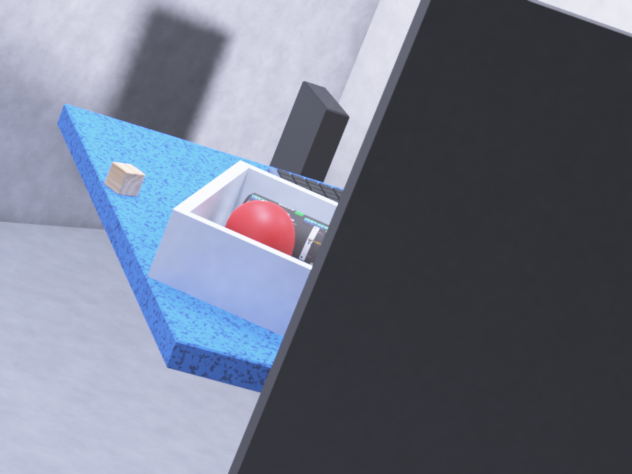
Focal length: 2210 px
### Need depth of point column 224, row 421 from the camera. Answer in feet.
14.8 ft

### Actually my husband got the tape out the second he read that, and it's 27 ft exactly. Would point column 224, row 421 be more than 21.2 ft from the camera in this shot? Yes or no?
yes

